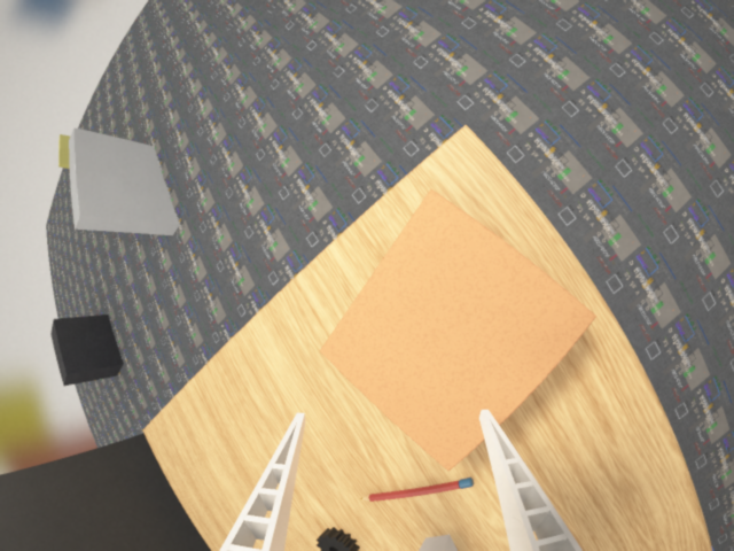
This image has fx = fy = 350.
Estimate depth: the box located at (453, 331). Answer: 16.8 cm
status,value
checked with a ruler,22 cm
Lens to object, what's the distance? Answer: 22 cm
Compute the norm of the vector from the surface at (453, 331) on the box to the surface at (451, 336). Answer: 0.4 cm
